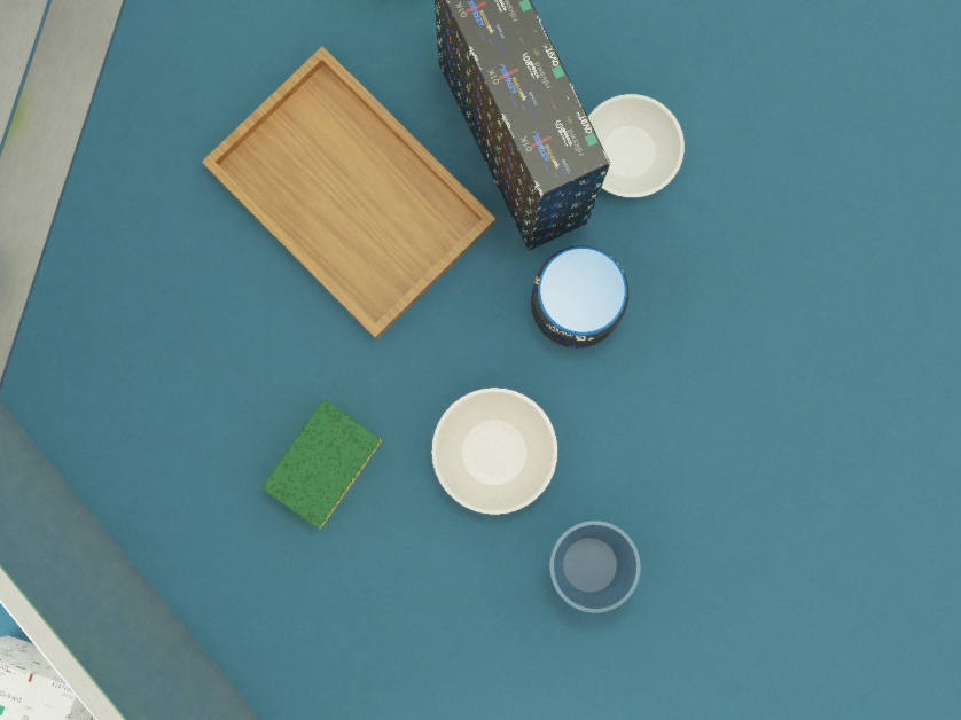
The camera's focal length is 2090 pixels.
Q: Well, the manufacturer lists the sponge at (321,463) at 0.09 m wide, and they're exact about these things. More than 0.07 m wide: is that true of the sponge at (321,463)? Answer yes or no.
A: Yes
